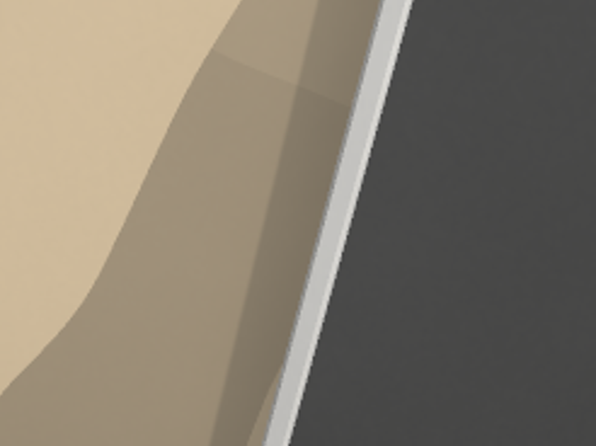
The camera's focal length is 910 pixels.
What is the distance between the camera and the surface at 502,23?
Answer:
7.1 centimeters
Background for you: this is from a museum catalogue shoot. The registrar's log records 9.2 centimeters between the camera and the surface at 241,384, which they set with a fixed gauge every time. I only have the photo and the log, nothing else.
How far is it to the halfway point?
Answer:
4.6 centimeters
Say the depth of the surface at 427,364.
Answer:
8.1 centimeters
